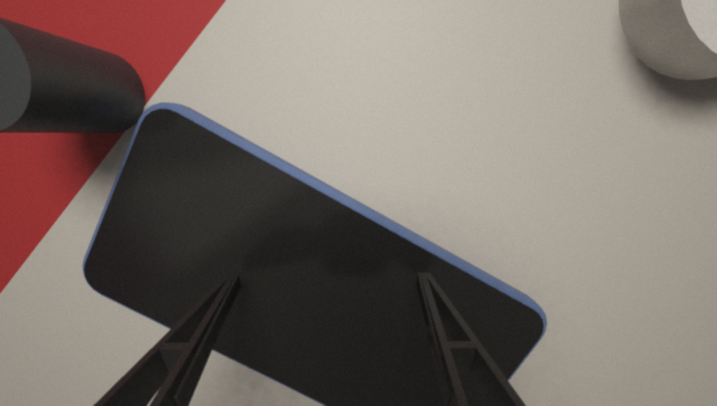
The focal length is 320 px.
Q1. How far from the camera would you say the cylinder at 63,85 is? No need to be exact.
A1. 8 centimeters.

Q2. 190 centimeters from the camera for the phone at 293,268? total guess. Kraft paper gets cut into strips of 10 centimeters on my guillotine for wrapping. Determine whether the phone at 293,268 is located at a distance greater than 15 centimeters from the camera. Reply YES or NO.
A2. NO.

